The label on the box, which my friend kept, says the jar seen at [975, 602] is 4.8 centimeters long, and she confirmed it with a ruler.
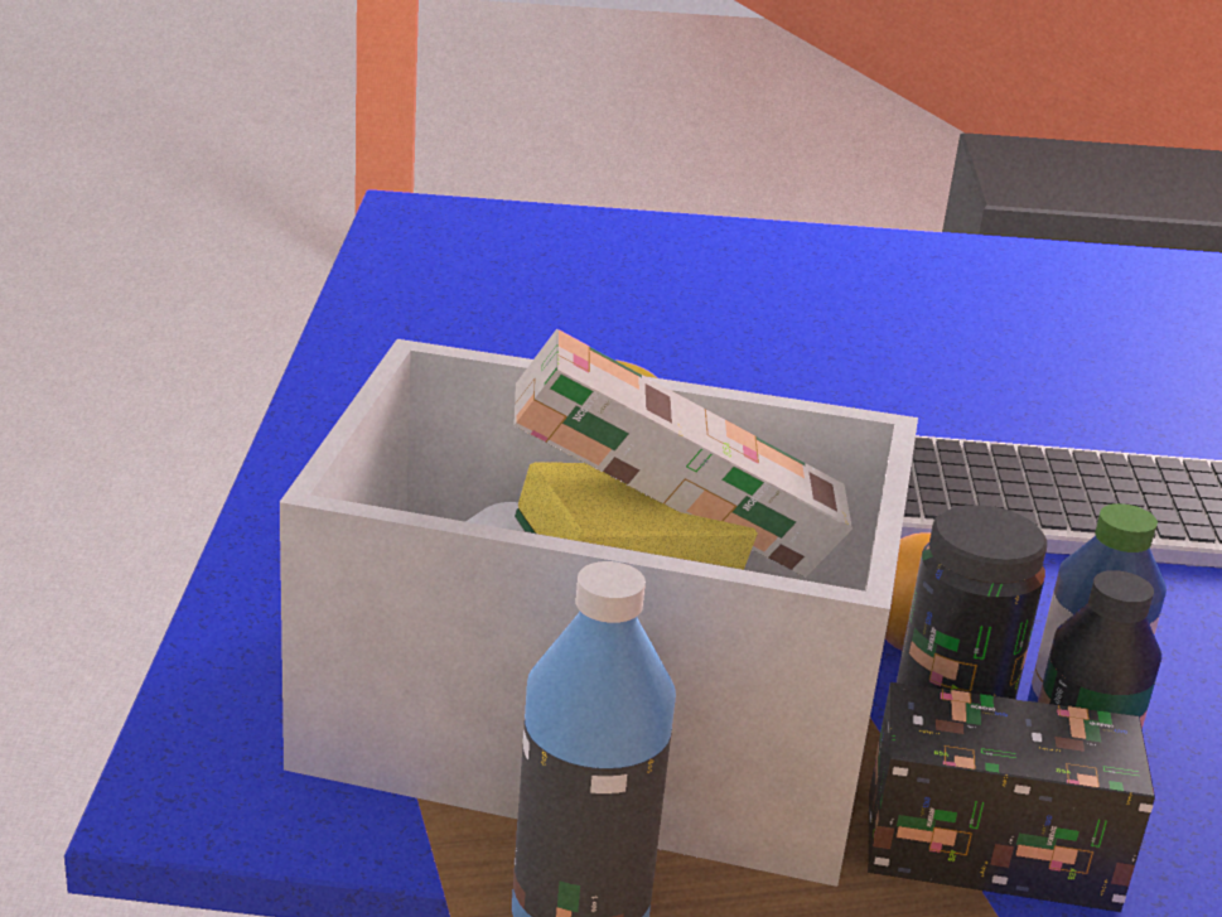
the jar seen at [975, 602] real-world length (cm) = 4.8
